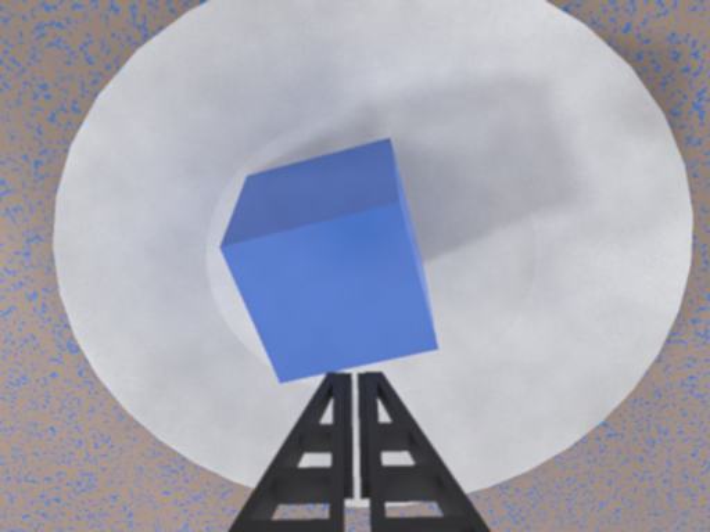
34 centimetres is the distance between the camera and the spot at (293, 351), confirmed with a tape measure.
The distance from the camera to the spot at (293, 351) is 34 centimetres.
